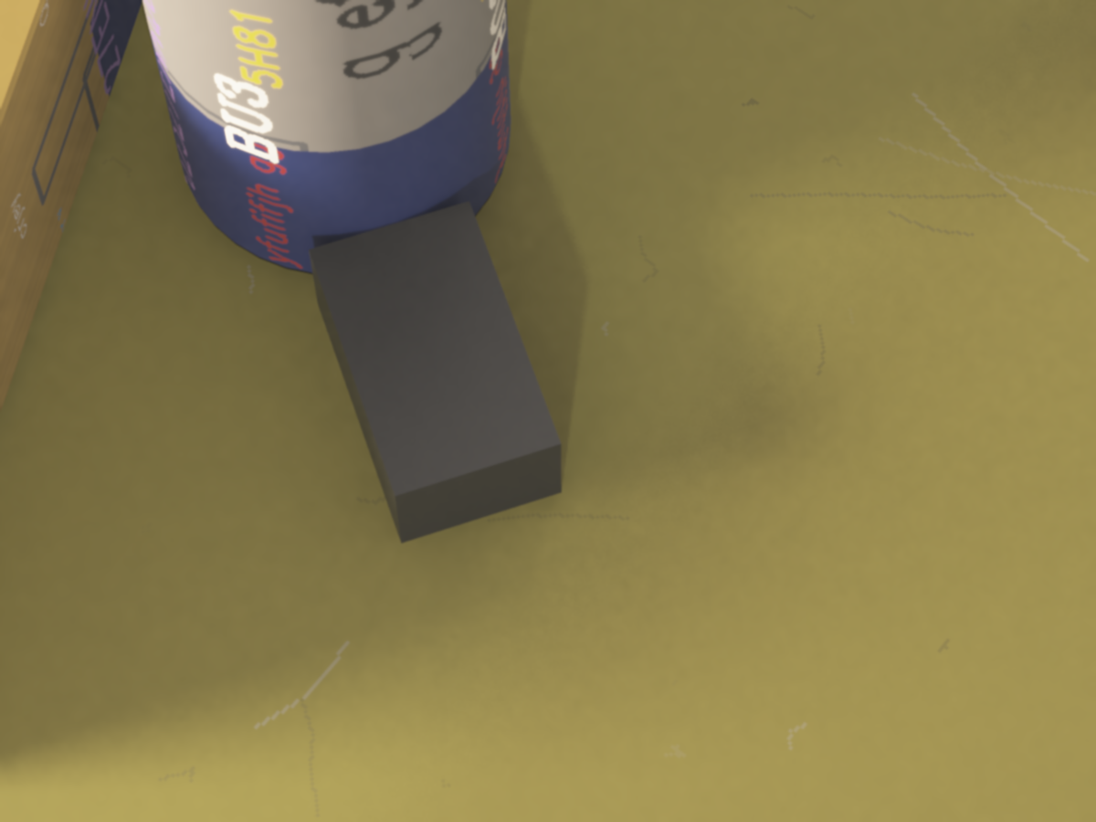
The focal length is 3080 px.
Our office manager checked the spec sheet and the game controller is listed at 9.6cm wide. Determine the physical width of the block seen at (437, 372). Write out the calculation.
Depth ≈ 57.2 cm
Opposite edges: (352, 400), (522, 340)
Span in pixels = sqrt((522 - 352)^2 + (400 - 340)^2) = 180 px
True span = depth * span in pixels / focal length = 57.2 * 180 / 3080 = 3.3 cm
